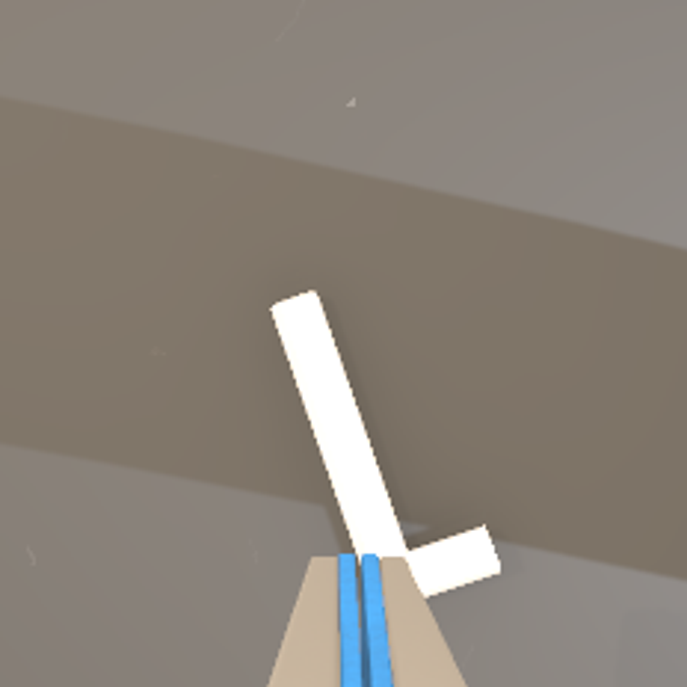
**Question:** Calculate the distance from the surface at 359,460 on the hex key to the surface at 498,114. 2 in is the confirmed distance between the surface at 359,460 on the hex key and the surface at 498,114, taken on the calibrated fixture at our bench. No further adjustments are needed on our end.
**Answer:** 2 in

